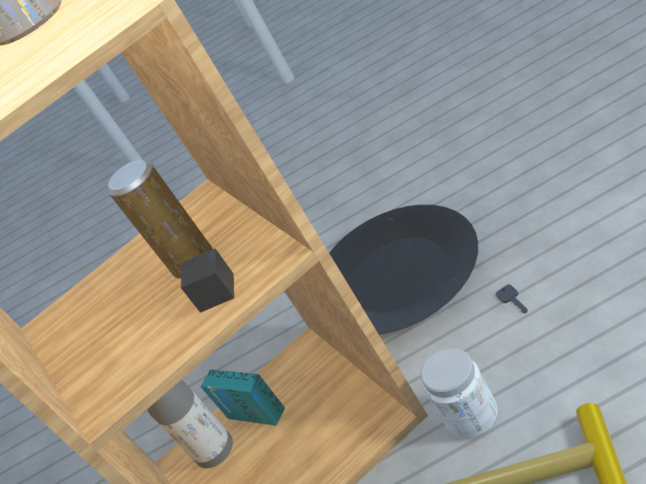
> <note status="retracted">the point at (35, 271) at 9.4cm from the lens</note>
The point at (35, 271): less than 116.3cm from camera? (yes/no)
no
